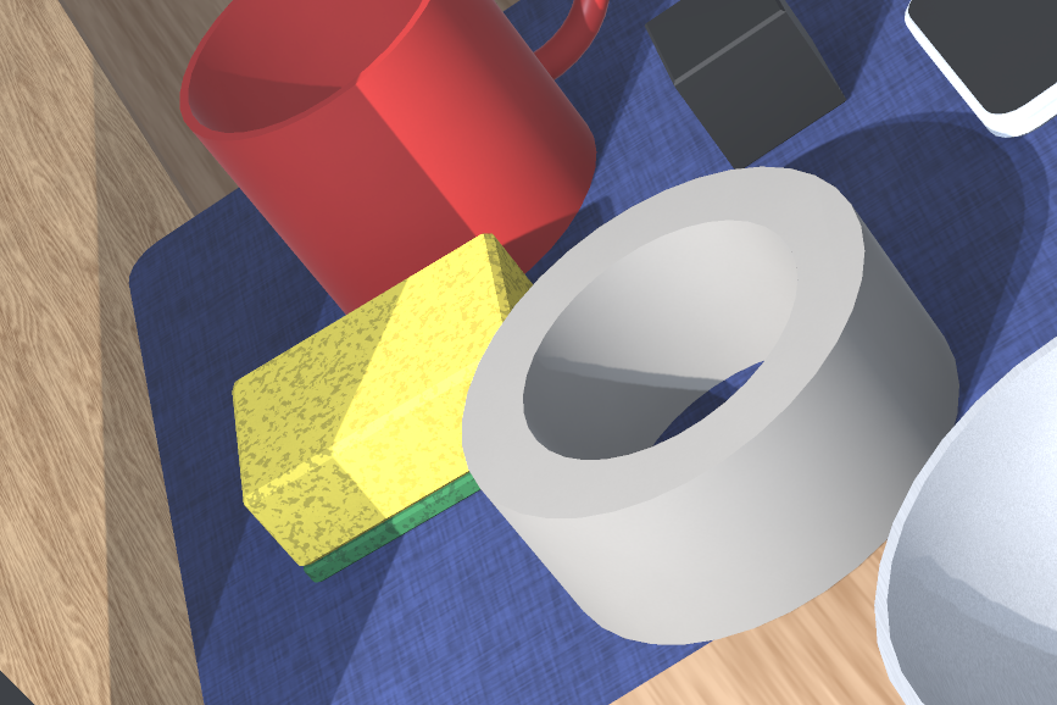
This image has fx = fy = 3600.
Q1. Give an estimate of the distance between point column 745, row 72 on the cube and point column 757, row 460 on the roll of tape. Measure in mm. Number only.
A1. 175

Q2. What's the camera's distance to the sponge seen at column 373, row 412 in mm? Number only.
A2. 933

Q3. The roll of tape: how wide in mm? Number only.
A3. 108

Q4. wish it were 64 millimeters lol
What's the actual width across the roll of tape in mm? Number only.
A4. 108

